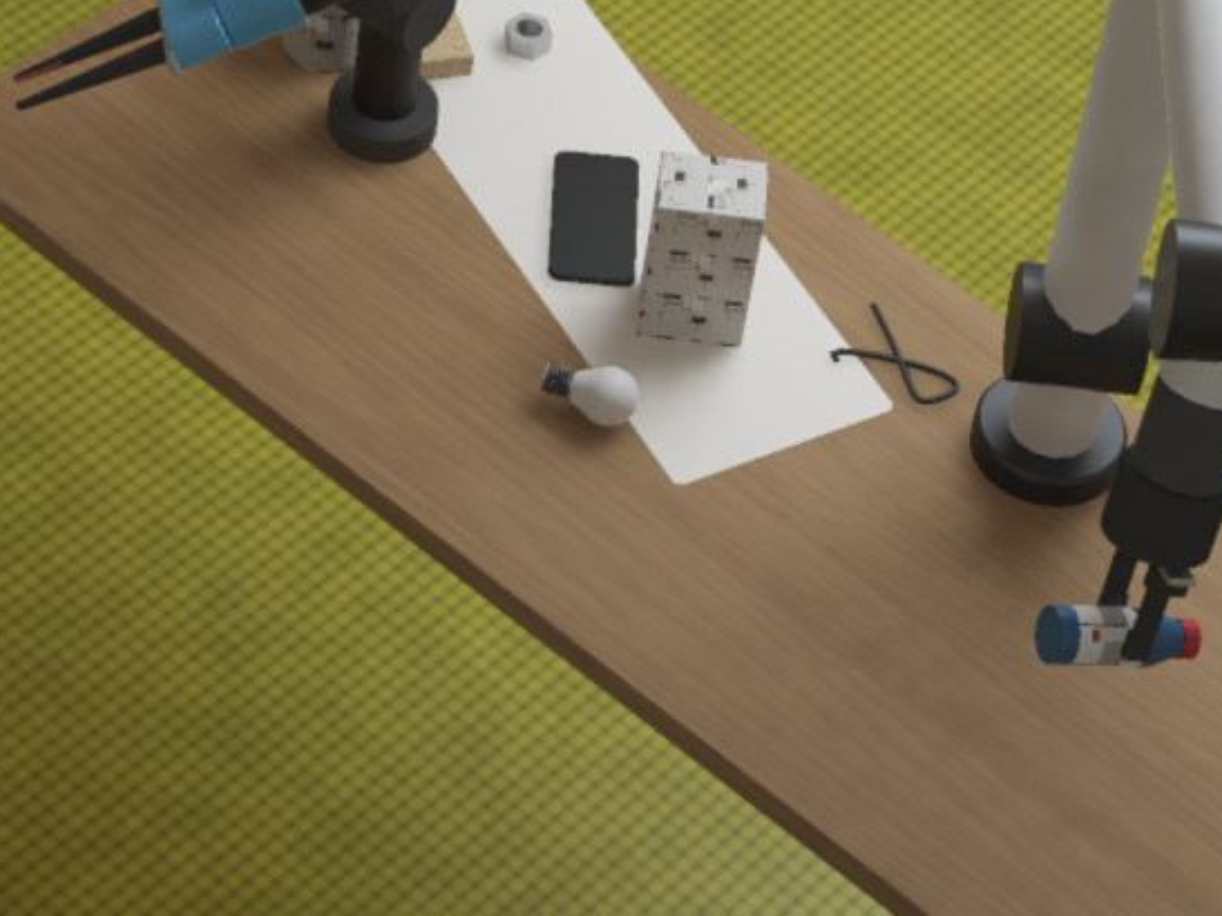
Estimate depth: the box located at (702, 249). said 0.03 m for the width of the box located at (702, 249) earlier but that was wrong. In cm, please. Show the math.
Actual size ≈ 8.9 cm
Opposite edges: (649, 240), (755, 258)
Apparent size = √((755 - 649)² + (258 - 240)²) = 108 px
Focal length ≈ 4390 px
Distance from the camera = focal length × actual size / apparent size = 4390 × 8.9 / 108 = 361.8 cm
